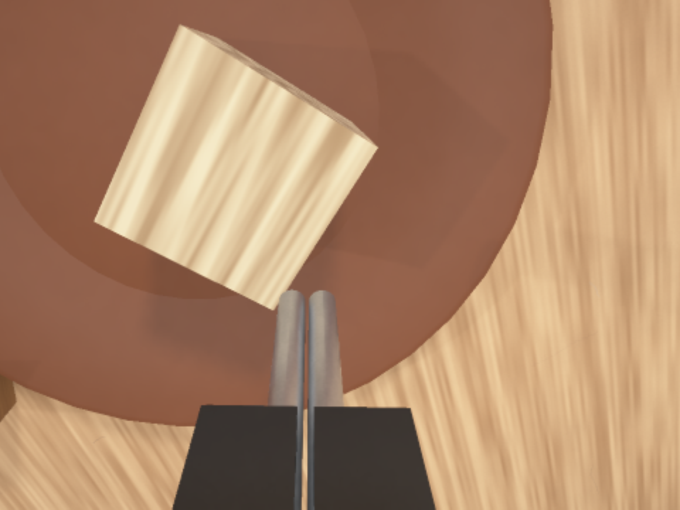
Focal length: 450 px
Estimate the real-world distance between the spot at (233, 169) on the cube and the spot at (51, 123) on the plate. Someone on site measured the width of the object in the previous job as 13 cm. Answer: roughly 9.7 cm
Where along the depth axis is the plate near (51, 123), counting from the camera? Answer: roughly 16.7 cm
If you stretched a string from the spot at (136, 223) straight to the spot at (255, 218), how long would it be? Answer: roughly 3.4 cm
